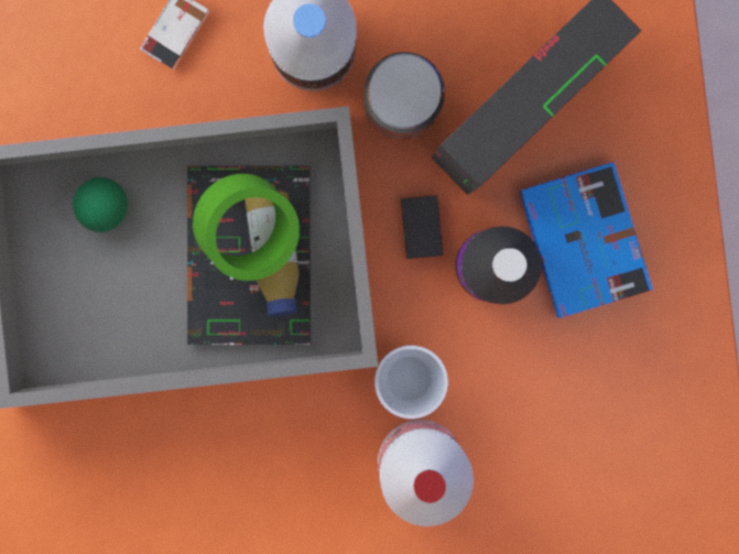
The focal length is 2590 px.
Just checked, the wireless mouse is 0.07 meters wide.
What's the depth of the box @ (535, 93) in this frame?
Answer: Approximately 2.42 meters.
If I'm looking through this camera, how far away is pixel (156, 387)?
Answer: It's about 2.57 meters away.
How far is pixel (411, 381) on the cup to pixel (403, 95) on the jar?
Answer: I'd say 0.32 meters.
